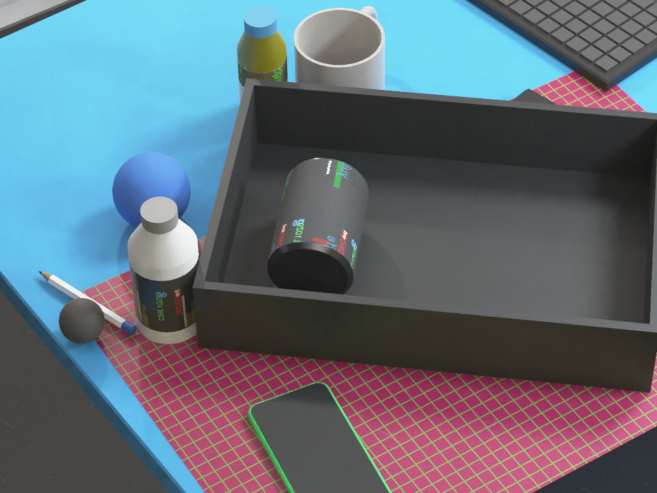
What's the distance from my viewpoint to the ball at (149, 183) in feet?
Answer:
5.7 ft
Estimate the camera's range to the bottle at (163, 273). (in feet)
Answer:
5.3 ft
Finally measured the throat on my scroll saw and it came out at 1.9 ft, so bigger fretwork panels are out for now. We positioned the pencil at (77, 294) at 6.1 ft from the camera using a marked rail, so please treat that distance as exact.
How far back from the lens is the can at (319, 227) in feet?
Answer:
5.9 ft
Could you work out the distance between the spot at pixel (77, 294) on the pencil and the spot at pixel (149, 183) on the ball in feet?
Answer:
0.4 ft
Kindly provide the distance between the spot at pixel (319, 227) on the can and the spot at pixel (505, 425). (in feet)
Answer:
0.8 ft
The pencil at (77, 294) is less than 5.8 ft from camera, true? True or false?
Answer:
false
